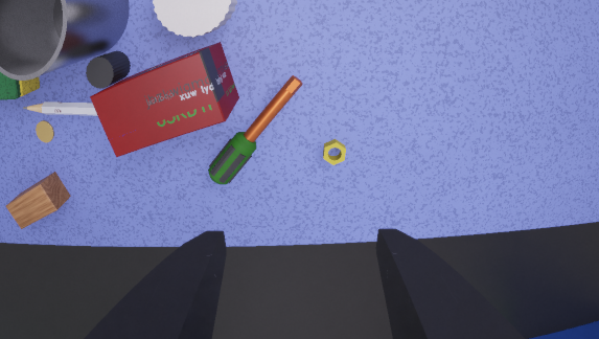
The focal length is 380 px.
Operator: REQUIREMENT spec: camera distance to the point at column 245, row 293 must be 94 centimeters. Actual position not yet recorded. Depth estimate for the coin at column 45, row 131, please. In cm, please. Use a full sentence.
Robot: Relative to the camera, the coin at column 45, row 131 sits at a depth of 27.3 centimeters.
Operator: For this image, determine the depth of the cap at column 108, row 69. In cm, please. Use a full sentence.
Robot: Relative to the camera, the cap at column 108, row 69 sits at a depth of 22.8 centimeters.
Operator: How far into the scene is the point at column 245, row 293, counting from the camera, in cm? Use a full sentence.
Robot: The z-distance from the camera to the point at column 245, row 293 is 117.2 centimeters.
